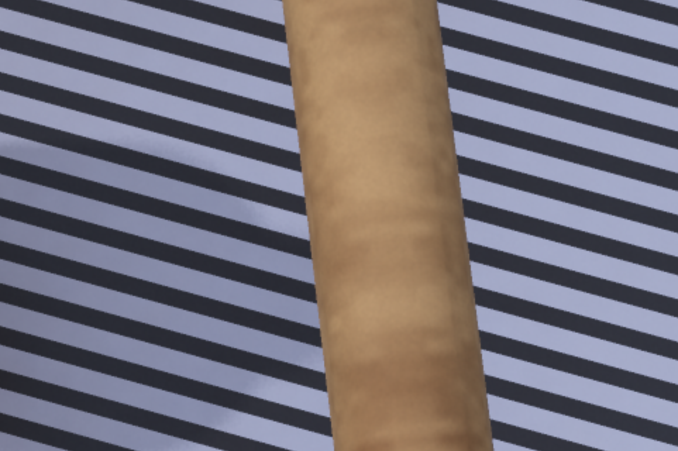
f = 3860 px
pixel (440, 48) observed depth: 53 centimeters
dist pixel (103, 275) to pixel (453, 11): 10 centimeters
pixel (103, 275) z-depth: 86 centimeters
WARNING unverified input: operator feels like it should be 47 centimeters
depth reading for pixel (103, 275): 86 centimeters
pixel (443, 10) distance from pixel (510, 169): 4 centimeters
